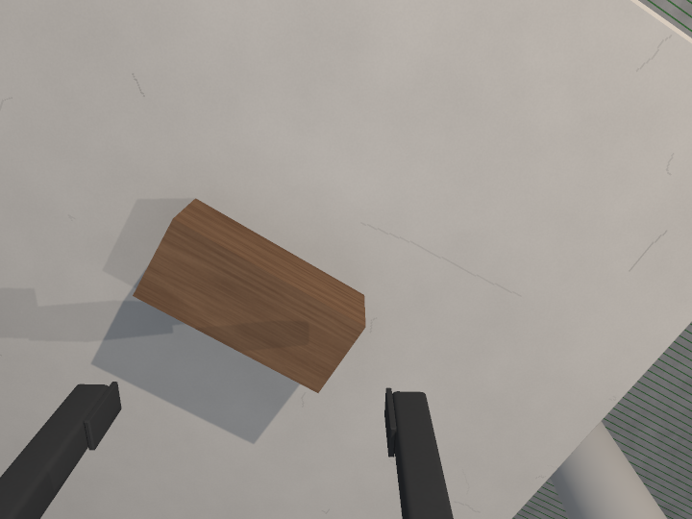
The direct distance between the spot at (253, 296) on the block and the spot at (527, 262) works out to 11 centimetres.
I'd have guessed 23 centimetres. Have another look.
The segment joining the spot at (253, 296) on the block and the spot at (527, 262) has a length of 11 centimetres.
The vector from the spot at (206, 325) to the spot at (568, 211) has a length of 15 centimetres.
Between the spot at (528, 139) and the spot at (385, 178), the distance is 6 centimetres.
